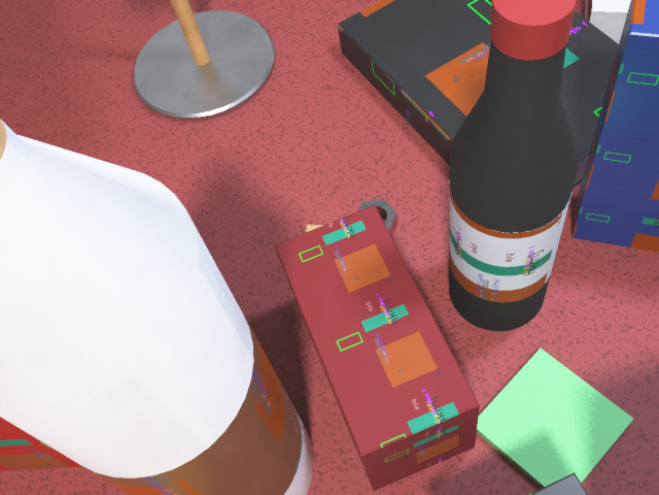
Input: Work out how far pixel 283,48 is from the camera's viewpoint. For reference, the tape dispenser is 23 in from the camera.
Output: Maybe 23.6 in.
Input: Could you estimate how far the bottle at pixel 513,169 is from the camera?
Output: Around 12.5 in.
